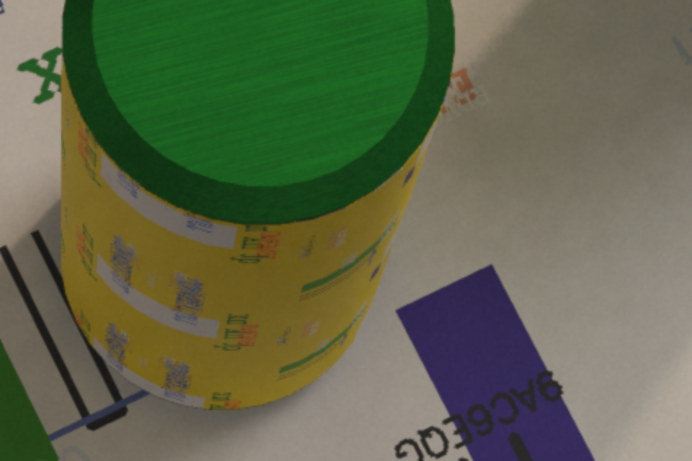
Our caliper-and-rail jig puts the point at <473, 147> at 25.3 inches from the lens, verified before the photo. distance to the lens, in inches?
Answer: 25.3 inches
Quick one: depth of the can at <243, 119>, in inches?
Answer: 19.8 inches
